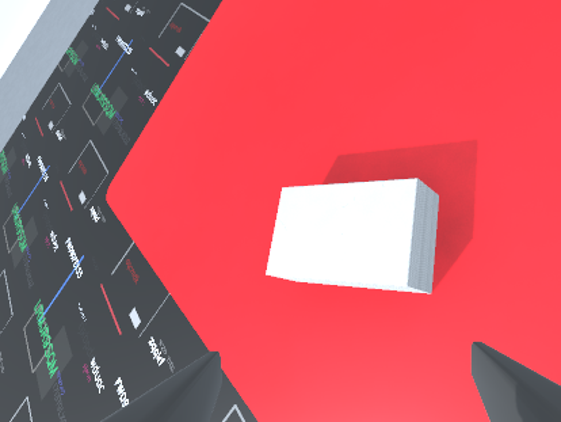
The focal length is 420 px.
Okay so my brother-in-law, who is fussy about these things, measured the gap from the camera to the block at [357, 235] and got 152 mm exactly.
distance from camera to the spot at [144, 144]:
320 mm
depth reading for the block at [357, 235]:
152 mm
